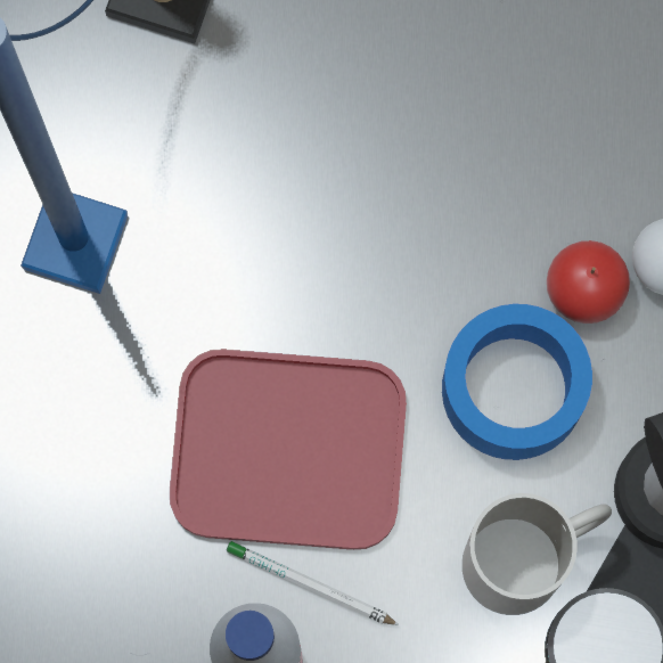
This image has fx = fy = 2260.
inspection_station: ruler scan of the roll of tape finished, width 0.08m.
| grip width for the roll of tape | 0.08m |
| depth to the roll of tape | 1.25m |
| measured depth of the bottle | 1.07m |
